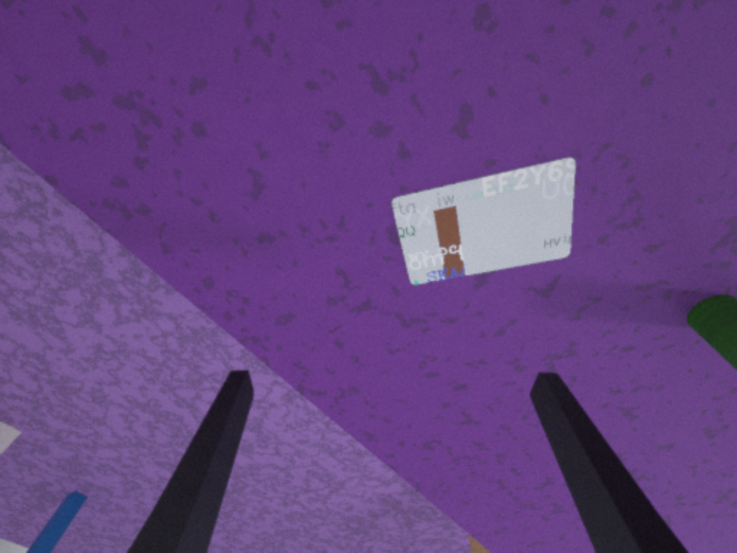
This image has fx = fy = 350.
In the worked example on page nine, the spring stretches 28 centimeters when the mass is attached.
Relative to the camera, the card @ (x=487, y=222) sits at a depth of 17.8 centimeters.
